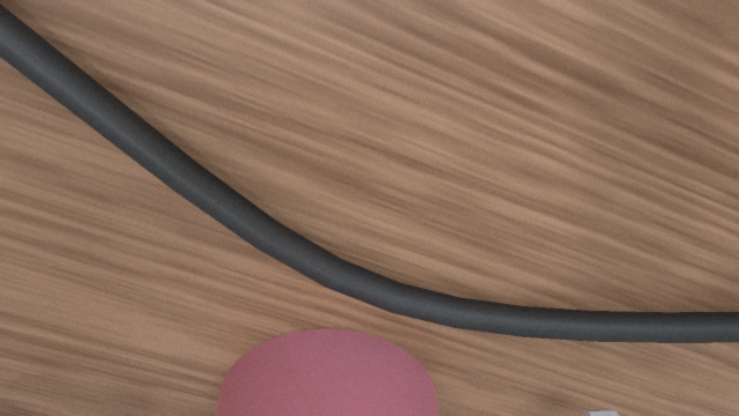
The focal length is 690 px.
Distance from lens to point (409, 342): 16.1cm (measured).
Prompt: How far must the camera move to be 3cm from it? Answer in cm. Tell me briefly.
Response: It works out to 13.1cm.

